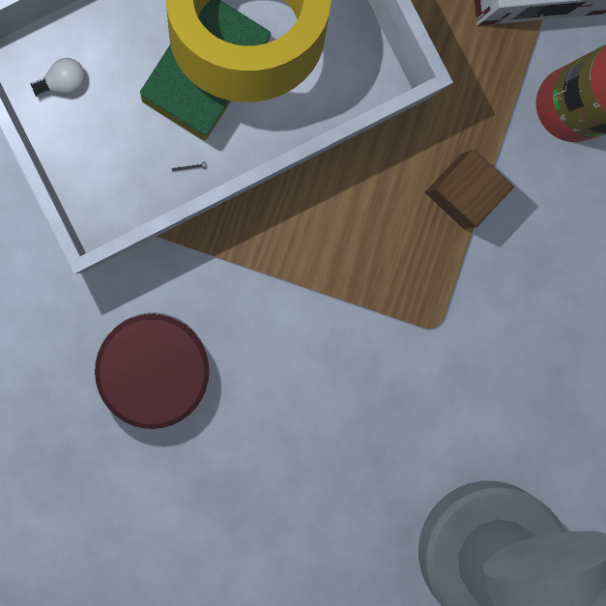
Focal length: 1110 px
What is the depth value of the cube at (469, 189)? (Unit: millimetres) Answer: 820 mm
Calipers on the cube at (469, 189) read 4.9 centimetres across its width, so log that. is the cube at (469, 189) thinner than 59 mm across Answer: yes
